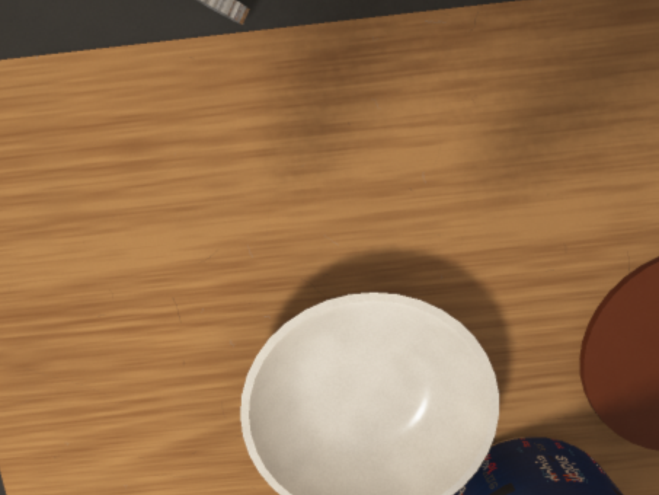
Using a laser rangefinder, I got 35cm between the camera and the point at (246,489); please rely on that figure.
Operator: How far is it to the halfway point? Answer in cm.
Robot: 17.5
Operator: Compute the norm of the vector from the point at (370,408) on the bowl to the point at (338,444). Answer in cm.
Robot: 2.7
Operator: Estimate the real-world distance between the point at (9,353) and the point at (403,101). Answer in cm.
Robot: 23.7
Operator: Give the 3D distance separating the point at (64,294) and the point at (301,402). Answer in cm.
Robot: 13.4
